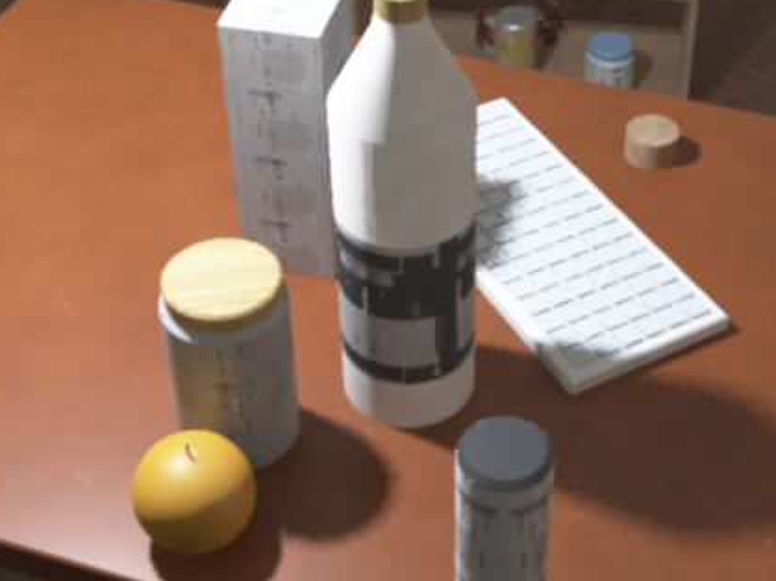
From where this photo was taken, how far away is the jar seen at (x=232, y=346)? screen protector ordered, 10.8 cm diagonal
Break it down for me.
Real size ≈ 7.6 cm
Edges: (167, 360), (293, 349)
Apparent size = √((293 - 167)² + (360 - 349)²) = 126 px
Focal length ≈ 1590 px
Distance = focal length × real size / apparent size = 1590 × 7.6 / 126 = 95.9 cm
